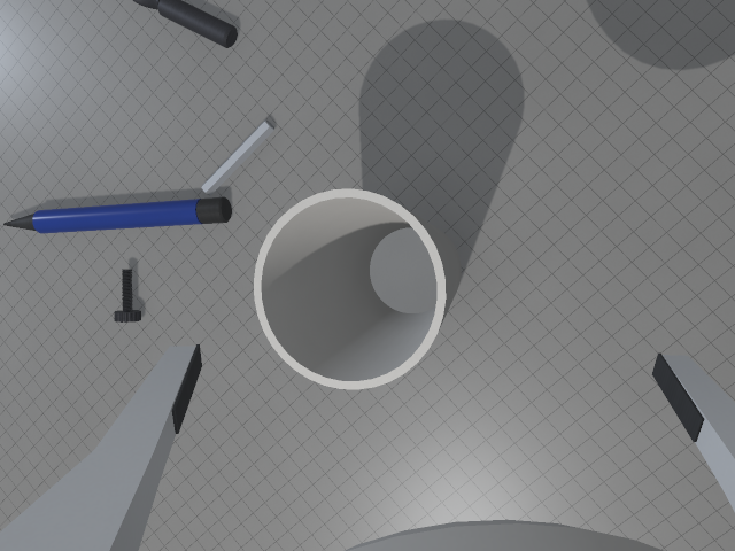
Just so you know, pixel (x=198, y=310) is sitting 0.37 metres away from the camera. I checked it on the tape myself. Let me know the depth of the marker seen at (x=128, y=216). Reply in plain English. Depth: 0.362 metres.
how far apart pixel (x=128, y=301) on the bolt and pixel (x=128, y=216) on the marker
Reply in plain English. 0.048 metres
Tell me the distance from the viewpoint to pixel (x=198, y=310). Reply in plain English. 0.37 metres, going by the figure you gave.
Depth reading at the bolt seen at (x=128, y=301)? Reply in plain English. The depth is 0.372 metres.
